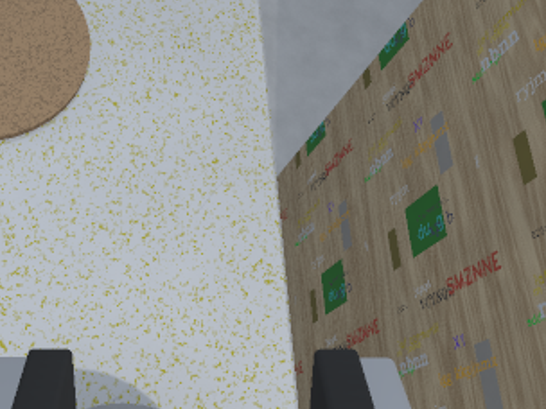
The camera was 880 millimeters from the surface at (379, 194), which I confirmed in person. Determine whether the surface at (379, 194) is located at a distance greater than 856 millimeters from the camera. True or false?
True

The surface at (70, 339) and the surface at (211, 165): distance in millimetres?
About 106 millimeters

